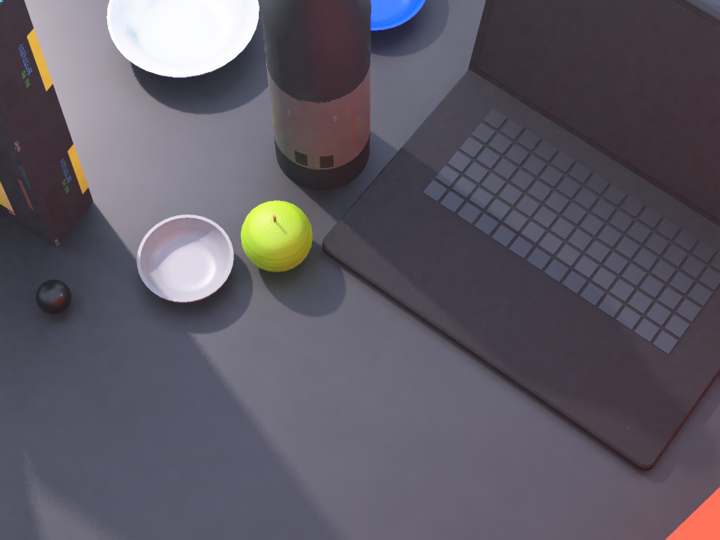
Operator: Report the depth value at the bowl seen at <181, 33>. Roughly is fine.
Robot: roughly 147 cm
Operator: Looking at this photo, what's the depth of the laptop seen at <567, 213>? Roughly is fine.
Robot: roughly 138 cm
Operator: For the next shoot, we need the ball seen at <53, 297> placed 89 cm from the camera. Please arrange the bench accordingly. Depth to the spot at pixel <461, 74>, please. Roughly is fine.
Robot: roughly 145 cm
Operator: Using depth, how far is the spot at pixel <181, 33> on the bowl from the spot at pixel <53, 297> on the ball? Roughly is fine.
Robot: roughly 31 cm
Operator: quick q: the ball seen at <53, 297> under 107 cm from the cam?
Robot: no
